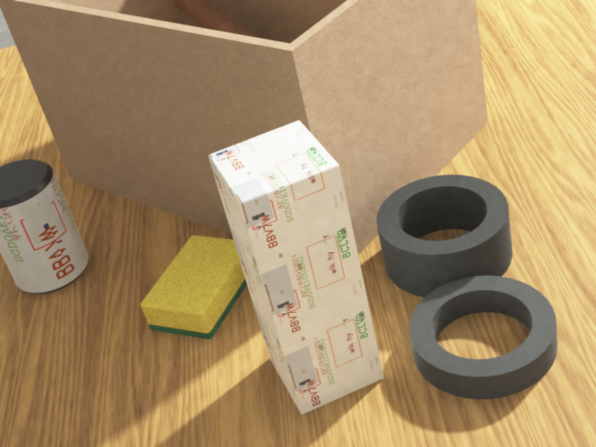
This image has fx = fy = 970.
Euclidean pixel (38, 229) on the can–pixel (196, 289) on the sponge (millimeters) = 164
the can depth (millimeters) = 881
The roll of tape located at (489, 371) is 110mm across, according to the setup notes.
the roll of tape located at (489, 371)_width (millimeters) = 110
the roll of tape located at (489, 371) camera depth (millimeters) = 713
